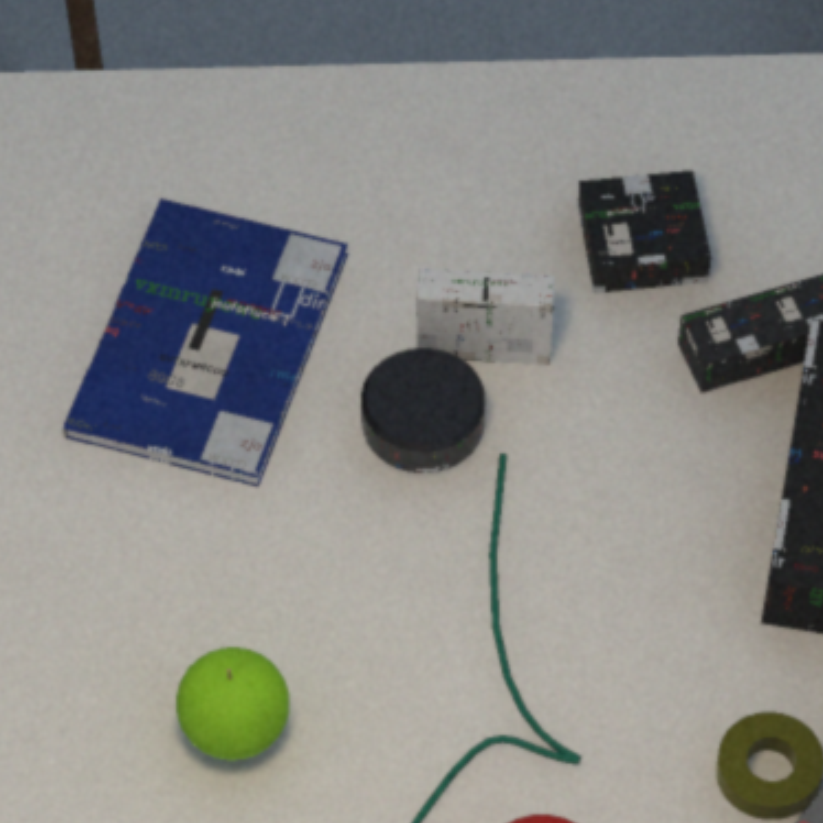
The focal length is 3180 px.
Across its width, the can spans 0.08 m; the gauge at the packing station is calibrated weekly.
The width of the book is 0.14 m.
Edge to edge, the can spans 0.08 m.
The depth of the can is 2.06 m.
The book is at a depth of 2.11 m.
